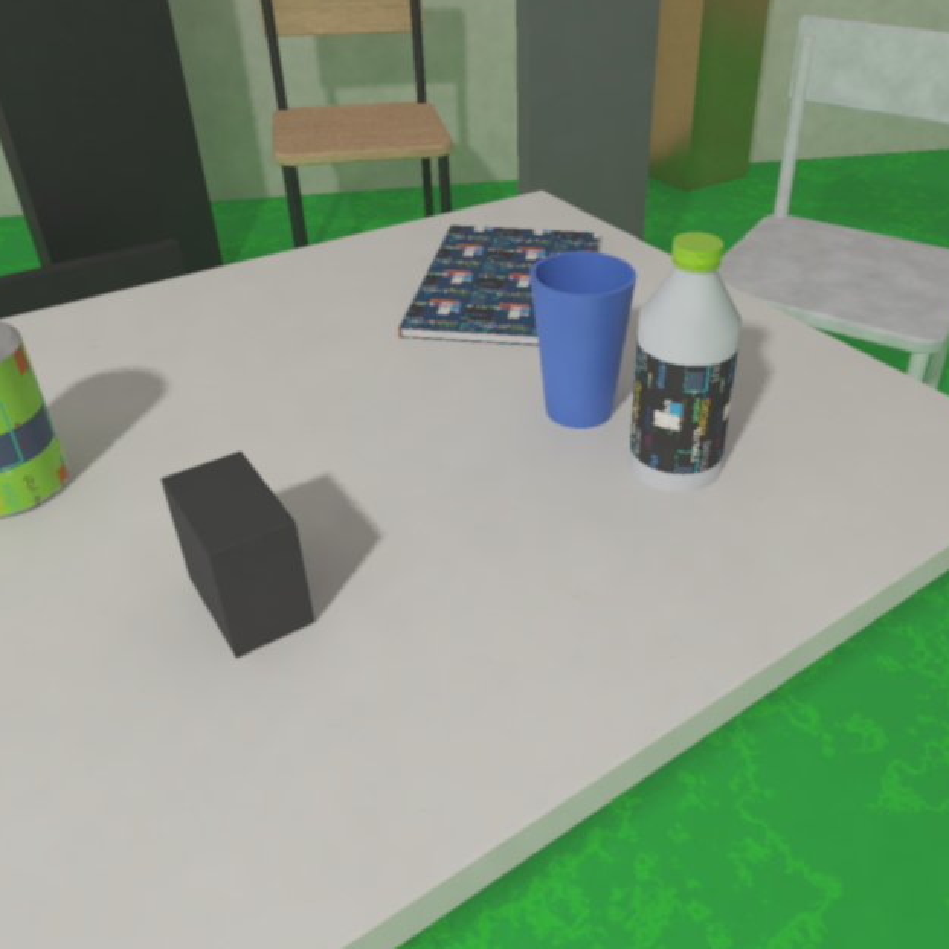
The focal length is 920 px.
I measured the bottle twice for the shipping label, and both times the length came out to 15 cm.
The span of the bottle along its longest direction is 15 cm.
